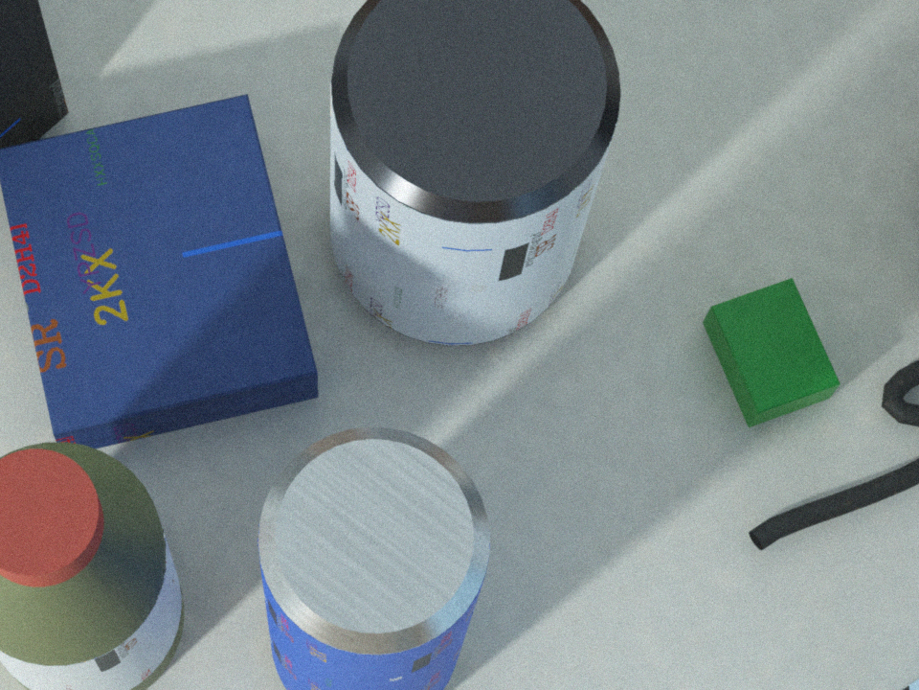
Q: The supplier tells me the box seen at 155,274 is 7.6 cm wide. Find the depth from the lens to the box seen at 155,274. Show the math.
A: Actual size ≈ 7.6 cm (as stated)
Edges: (26, 303), (286, 245)
Apparent size = √((286 - 26)² + (303 - 245)²) = 266 px
Focal length ≈ 2230 px
Depth = focal length · actual size / apparent size = 2230 · 7.6 / 266 = 63.7 cm
